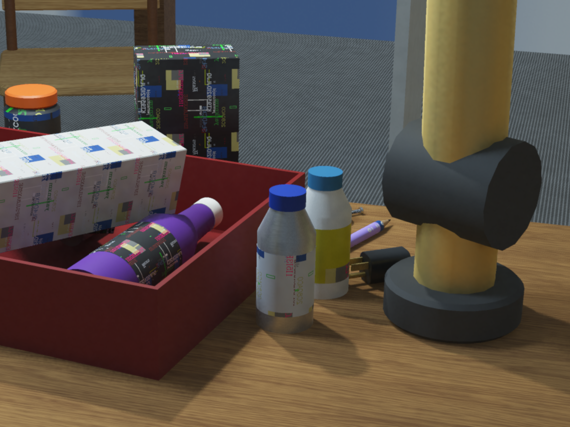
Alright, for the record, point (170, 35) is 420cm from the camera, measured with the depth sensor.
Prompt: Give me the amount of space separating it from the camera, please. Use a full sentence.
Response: Point (170, 35) has a depth from the camera of 420cm.

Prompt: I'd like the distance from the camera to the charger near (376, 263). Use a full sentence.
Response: The depth of the charger near (376, 263) is 105cm.

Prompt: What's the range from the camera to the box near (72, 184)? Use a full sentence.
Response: The camera sees the box near (72, 184) at a depth of 98cm.

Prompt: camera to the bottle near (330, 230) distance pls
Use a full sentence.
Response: Relative to the camera, the bottle near (330, 230) sits at a depth of 100.7cm.

